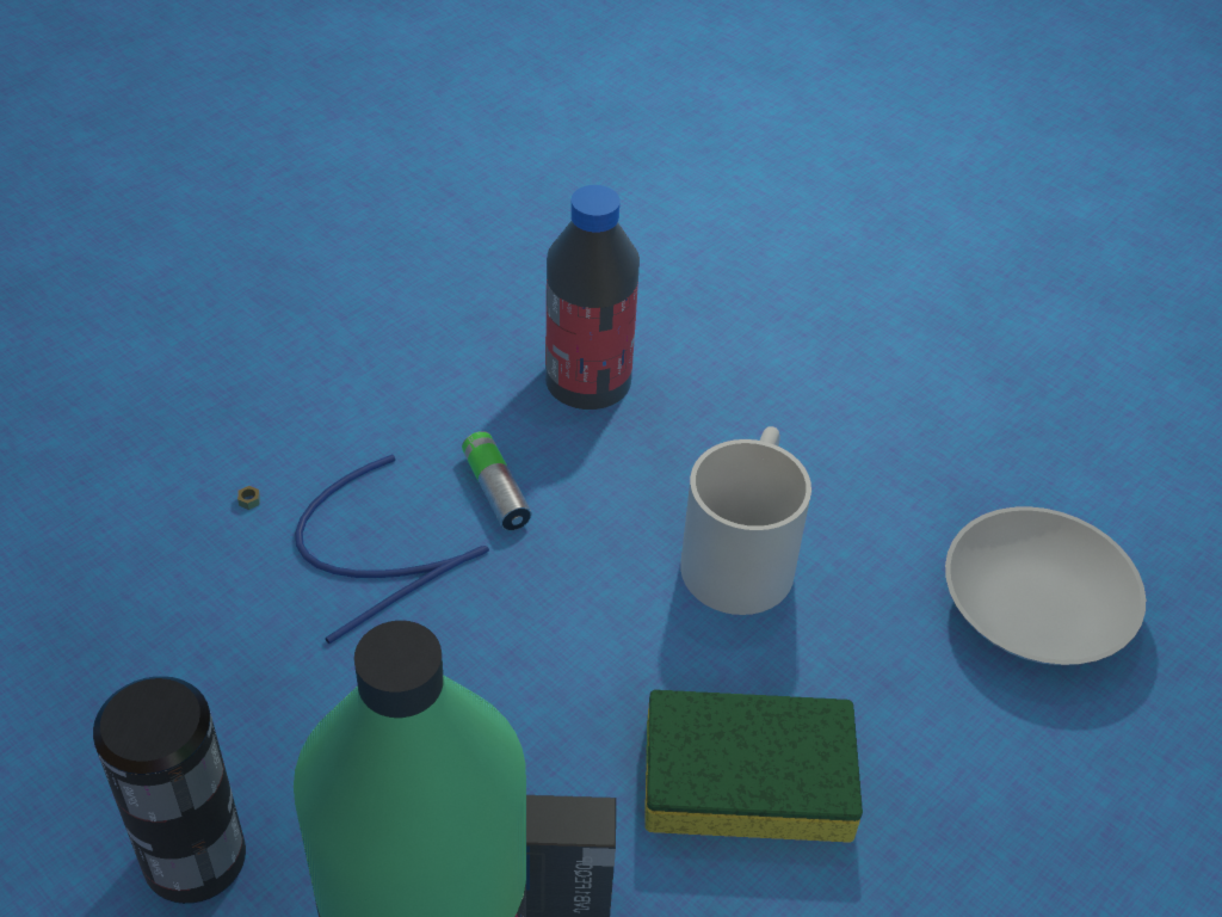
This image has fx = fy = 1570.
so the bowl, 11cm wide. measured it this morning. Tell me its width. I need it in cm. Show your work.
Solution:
True span = 11.0 cm (your figure)
There's nothing to calculate: the width is 11.0 cm.
